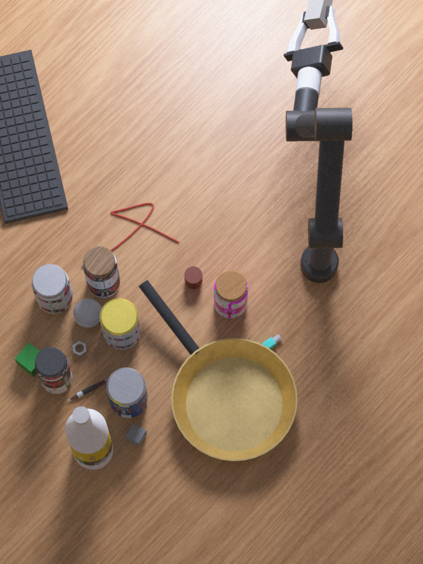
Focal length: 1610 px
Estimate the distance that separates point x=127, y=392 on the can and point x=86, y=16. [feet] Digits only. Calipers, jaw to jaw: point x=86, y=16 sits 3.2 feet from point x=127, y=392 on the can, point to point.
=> 3.2
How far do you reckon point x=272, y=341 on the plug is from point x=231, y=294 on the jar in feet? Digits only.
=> 0.6
